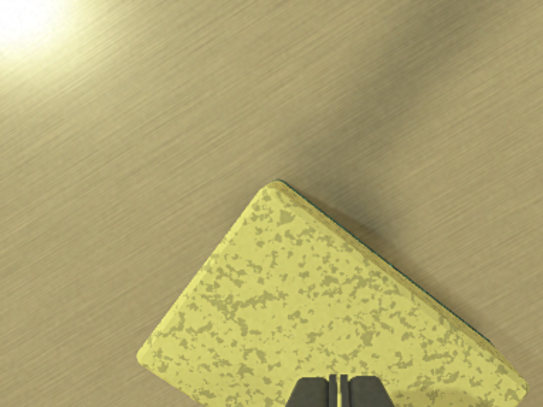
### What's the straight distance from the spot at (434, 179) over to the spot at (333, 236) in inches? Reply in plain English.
2 in

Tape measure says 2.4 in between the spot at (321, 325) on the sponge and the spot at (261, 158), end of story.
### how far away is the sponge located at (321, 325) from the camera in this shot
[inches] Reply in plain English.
The depth is 5 in.

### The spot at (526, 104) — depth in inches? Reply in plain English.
5.7 in from the camera.

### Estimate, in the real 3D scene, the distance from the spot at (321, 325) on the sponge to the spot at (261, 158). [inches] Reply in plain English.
It's 2.4 in.

